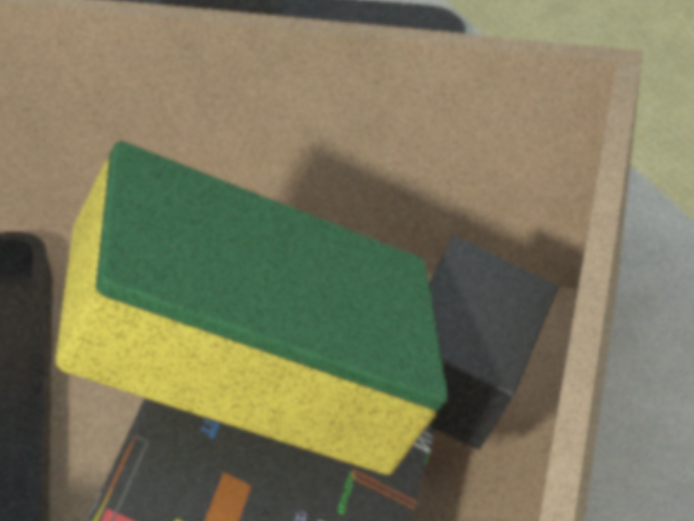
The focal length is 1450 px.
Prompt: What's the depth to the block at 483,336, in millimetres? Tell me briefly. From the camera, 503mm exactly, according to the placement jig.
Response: No need to estimate: it's 503mm.

